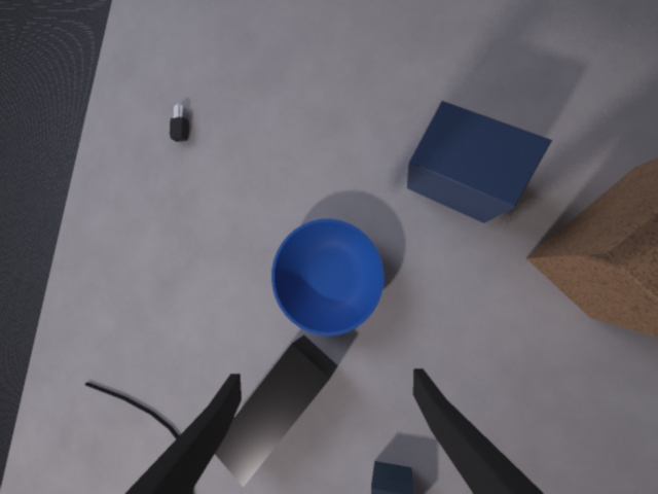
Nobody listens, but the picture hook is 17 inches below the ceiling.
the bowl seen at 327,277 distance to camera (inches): 11
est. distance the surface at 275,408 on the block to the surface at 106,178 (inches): 13
